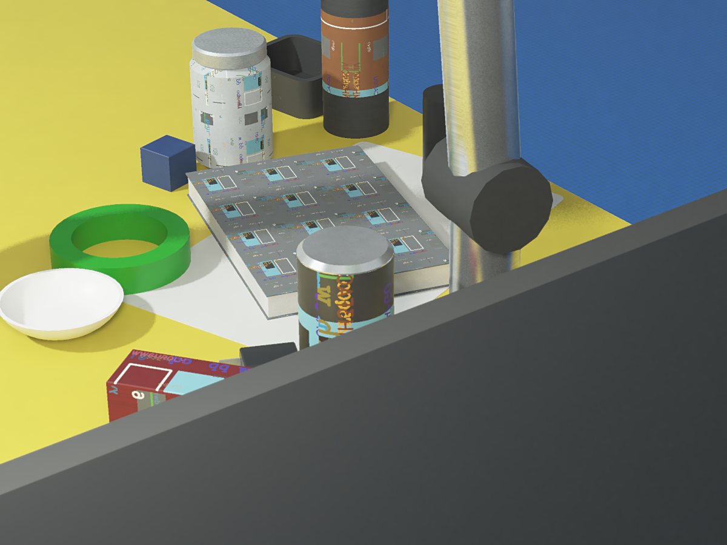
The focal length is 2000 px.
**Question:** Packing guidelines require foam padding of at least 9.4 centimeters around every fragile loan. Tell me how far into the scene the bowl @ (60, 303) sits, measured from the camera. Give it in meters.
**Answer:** 1.523 m

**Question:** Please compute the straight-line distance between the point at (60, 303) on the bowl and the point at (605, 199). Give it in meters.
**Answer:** 1.952 m

